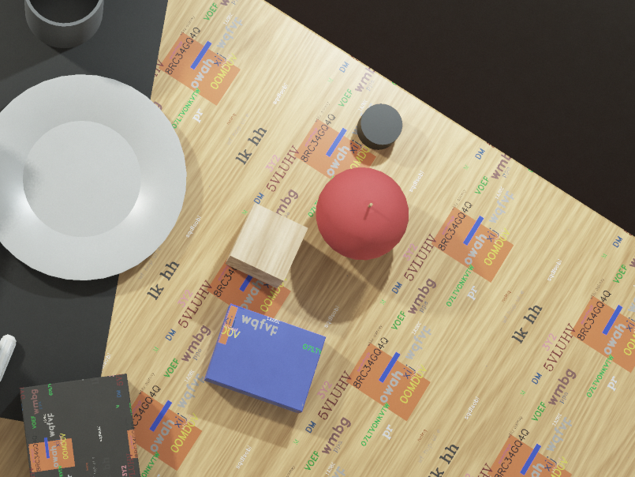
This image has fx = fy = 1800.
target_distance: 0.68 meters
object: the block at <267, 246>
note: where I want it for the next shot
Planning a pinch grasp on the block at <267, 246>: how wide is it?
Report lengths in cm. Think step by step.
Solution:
Distance from the camera ≈ 160.8 cm
Edge pixels: (239, 233), (294, 258)
Size in pixels = √((294 − 239)² + (258 − 233)²) = 60 px
Actual size = distance from the camera × size in pixels / focal length = 160.8 × 60 / 1800 = 5.4 cm
